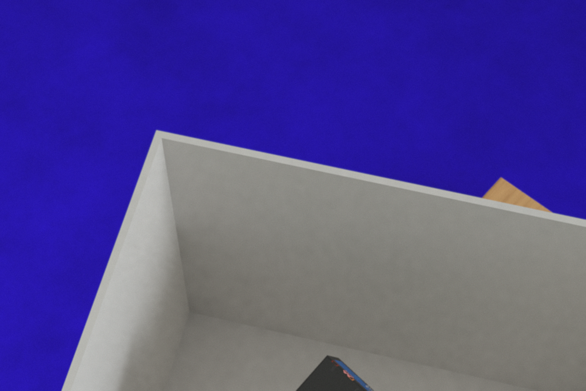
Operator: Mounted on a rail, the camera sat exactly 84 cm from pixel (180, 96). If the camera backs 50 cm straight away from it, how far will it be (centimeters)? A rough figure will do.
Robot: 134 cm
